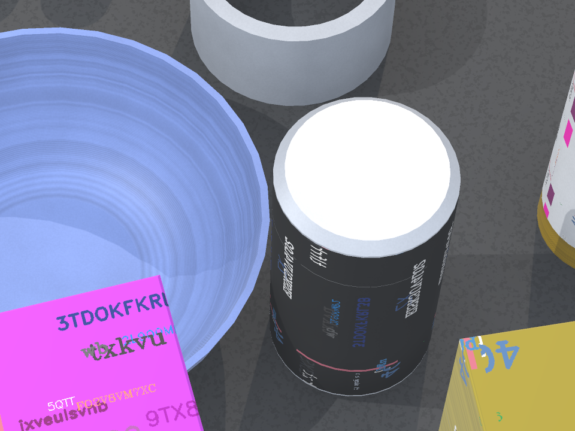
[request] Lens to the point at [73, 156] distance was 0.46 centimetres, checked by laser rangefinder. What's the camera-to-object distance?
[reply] Roughly 75.1 centimetres. The 0.46 centimetres figure must have the wrong number or unit.
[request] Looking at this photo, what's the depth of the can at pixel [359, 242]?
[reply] 60.4 centimetres
